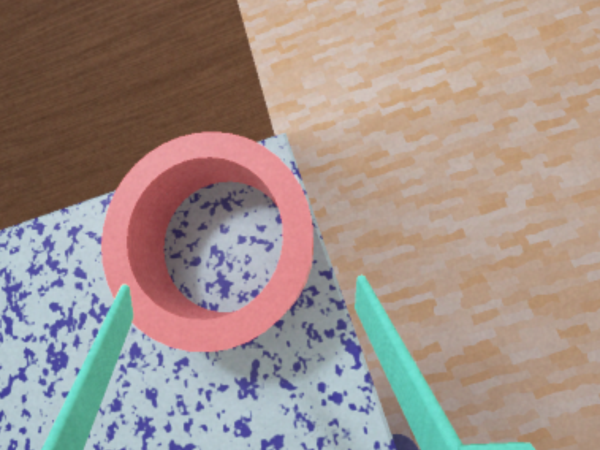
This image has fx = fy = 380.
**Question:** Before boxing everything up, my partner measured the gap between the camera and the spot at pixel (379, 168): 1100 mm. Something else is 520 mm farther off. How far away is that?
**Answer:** 1620 mm

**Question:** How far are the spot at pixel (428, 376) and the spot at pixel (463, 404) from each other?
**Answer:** 90 mm

